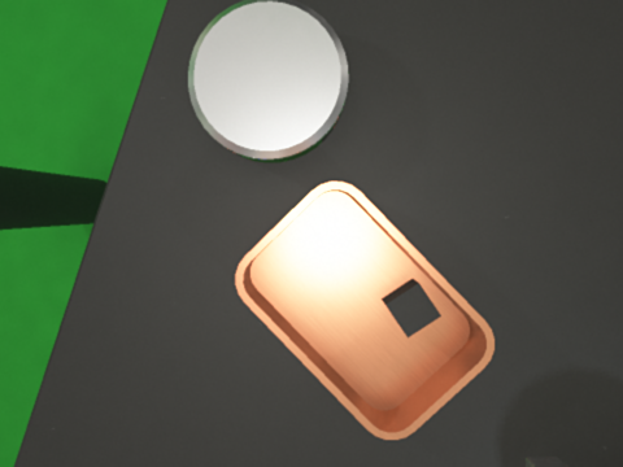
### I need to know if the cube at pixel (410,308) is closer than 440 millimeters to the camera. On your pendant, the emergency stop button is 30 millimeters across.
yep

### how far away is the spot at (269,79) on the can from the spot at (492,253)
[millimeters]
approx. 160 millimeters

